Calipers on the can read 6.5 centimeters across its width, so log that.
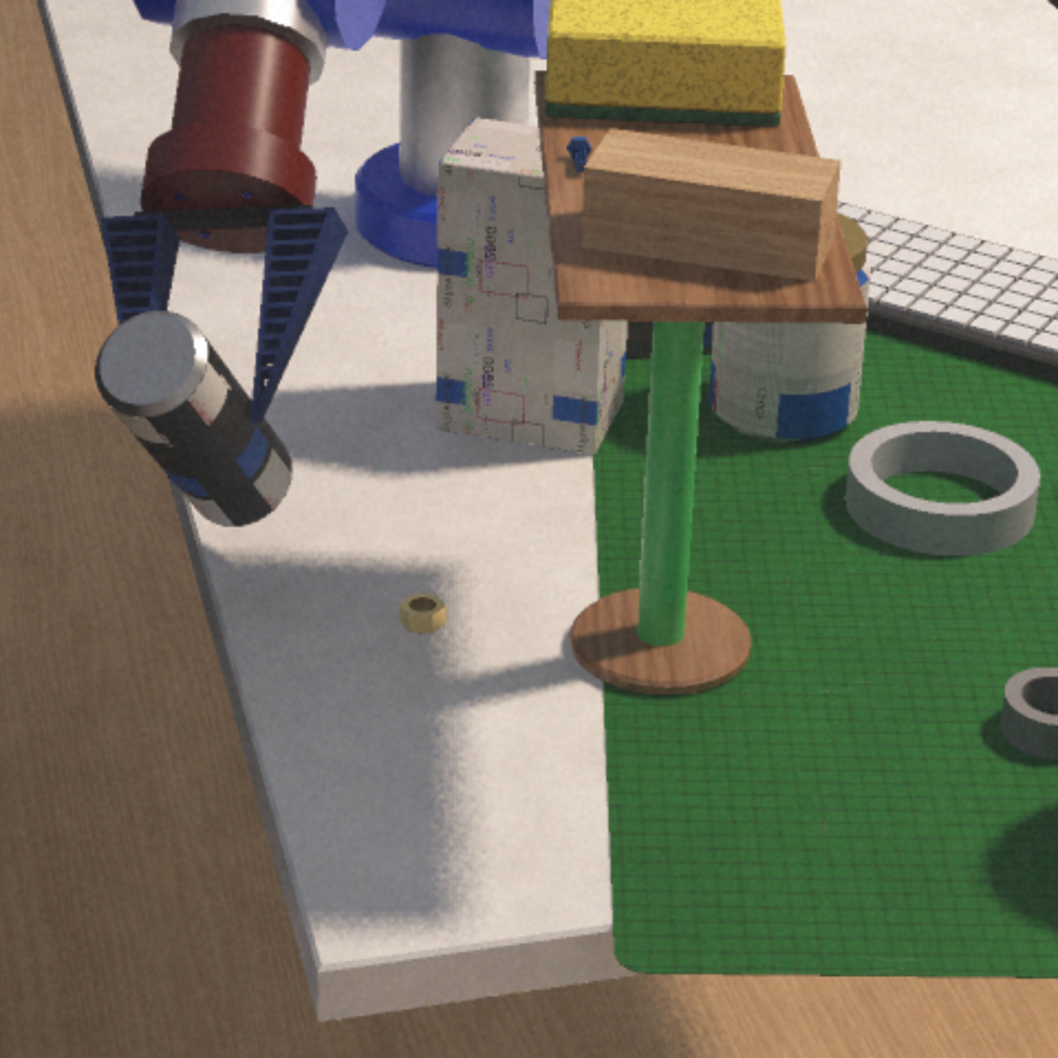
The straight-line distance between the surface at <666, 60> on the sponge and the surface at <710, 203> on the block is 18.9 centimeters.
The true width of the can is 6.5 centimeters.
